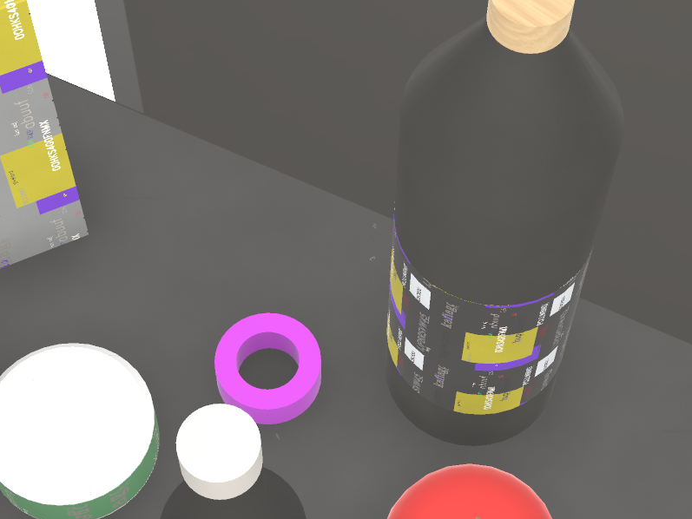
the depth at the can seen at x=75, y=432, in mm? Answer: It's 800 mm away.
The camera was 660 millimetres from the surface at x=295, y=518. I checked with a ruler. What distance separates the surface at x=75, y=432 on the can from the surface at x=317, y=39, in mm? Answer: It comes to 462 mm.
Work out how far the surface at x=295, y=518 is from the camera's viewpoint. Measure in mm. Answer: According to the information above, 660 mm.
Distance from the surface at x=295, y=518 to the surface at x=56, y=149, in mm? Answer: Straight line: 252 mm.
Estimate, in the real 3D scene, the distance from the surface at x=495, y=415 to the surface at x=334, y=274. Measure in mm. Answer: 130 mm
